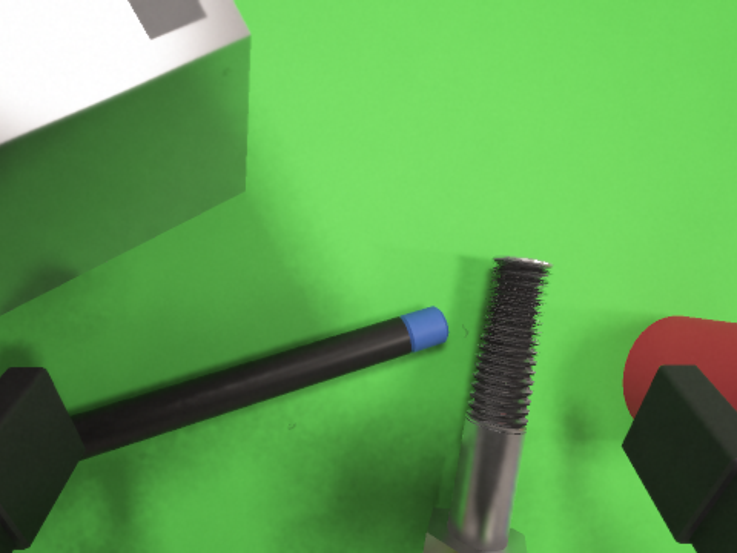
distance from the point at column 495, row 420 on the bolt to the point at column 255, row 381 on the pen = 0.06 metres
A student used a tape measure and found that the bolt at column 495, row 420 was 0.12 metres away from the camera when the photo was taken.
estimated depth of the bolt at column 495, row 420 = 0.12 metres
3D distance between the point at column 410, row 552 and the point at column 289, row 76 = 0.137 metres
